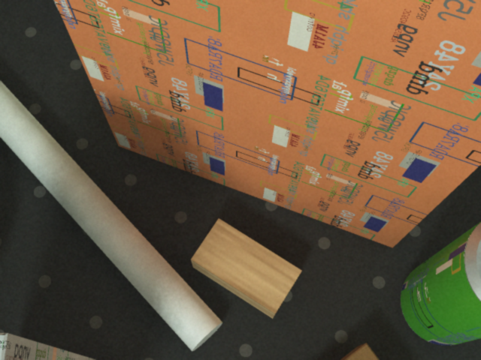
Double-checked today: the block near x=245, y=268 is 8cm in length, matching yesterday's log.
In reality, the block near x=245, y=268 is 4cm wide.
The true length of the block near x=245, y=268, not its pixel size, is 8cm.
